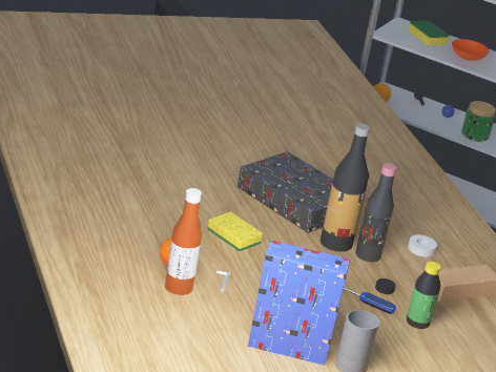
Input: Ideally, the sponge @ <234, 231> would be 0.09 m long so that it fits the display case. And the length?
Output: About 0.11 m.
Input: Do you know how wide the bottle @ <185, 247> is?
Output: About 0.06 m.
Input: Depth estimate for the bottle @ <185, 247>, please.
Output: About 2.7 m.
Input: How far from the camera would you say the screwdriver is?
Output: About 2.83 m.
